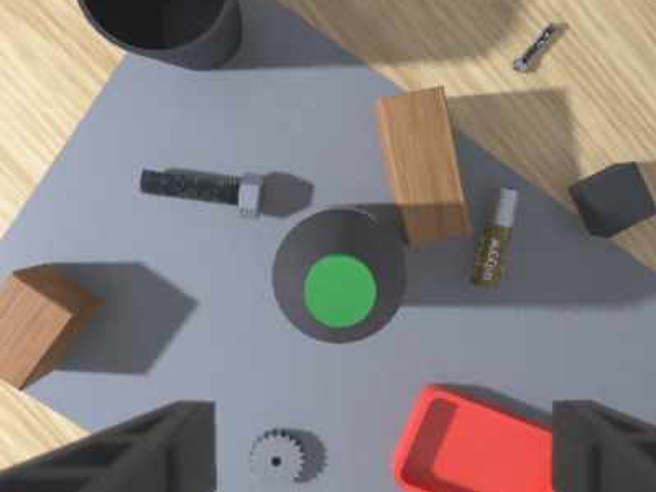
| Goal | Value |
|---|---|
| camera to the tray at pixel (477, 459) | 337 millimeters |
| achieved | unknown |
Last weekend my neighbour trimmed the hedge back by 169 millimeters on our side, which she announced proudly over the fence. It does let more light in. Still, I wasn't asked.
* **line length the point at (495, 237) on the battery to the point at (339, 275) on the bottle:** 184 millimeters.
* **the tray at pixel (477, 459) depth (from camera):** 481 millimeters.
